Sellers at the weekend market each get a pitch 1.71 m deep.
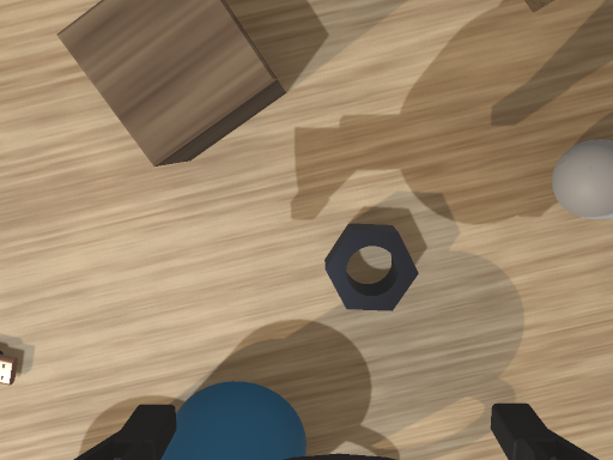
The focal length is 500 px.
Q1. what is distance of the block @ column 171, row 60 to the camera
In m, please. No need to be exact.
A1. roughly 0.18 m

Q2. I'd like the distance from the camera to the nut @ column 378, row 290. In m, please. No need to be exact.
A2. roughly 0.24 m

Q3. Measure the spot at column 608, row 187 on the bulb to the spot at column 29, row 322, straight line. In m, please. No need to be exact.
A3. roughly 0.29 m

